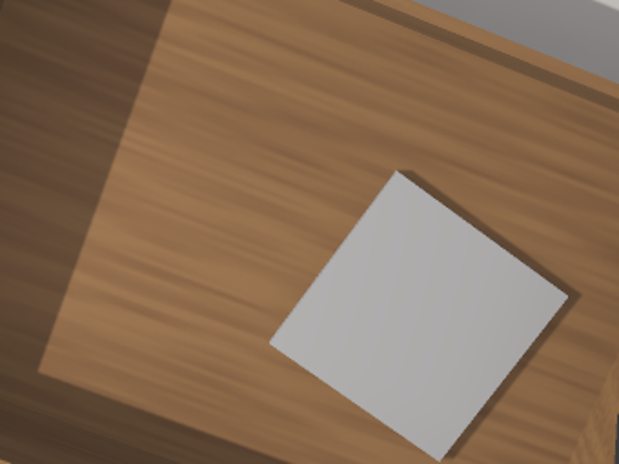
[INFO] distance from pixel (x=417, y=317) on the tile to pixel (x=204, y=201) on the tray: 60 mm
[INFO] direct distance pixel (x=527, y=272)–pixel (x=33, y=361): 126 mm
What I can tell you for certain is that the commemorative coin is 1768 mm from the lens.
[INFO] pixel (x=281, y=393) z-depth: 242 mm
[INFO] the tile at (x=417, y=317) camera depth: 237 mm
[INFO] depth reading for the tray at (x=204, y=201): 234 mm
